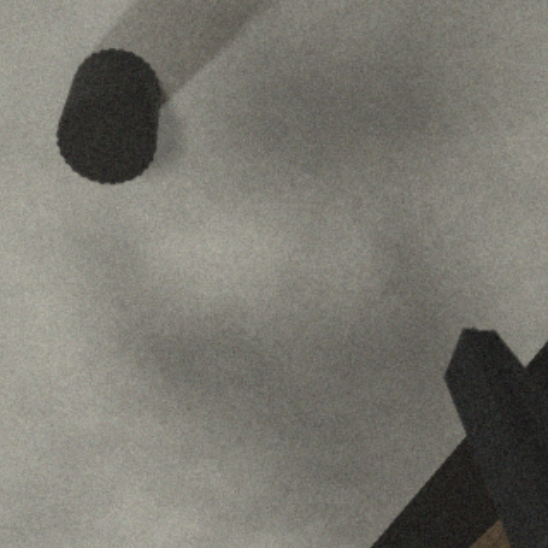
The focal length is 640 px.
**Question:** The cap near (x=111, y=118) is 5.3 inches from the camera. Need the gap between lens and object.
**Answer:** 5.3 inches

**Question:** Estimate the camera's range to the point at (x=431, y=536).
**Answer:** 71.6 inches

